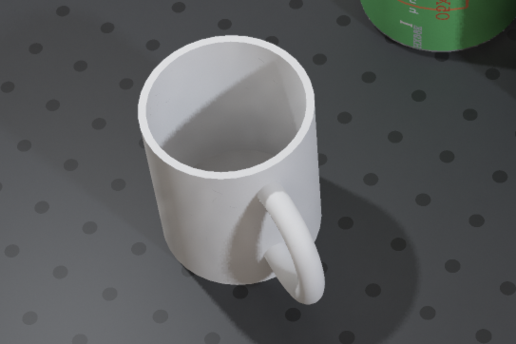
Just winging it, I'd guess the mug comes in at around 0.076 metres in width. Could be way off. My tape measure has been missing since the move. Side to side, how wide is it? Roughly 0.064 metres
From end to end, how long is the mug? Roughly 0.101 metres
